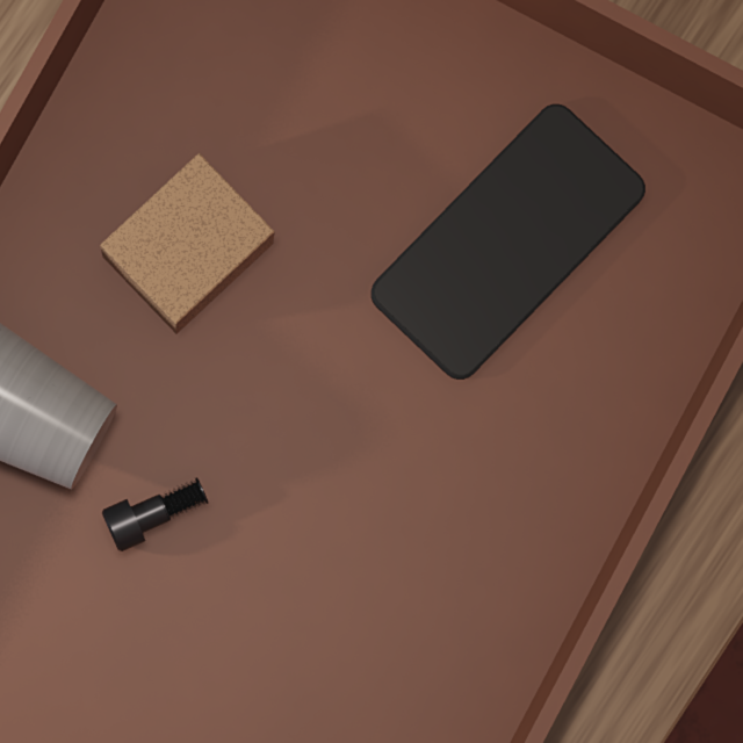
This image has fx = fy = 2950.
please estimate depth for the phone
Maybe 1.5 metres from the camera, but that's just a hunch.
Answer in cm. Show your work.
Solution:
Real size ~ 15.2 cm
Opposite edges: (411, 341), (604, 141)
Size in the image = sqrt((604 - 411)**2 + (341 - 141)**2) = 278 px
Depth = focal length * real size / size in the image = 2950 * 15.2 / 278 = 161.3 cm
